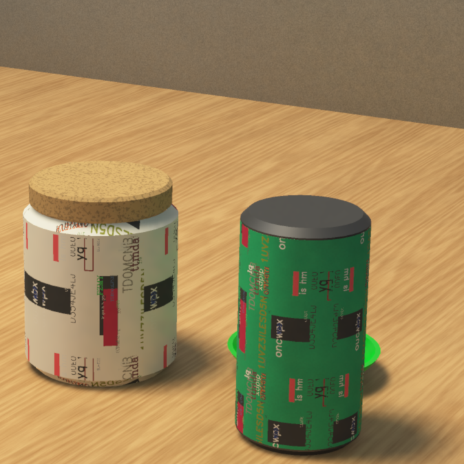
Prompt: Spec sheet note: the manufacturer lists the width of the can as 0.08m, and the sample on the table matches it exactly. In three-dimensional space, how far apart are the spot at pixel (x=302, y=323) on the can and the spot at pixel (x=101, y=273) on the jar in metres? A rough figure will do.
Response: 0.16m

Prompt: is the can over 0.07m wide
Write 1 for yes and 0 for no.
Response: 1

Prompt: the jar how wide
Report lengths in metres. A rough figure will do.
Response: 0.11m

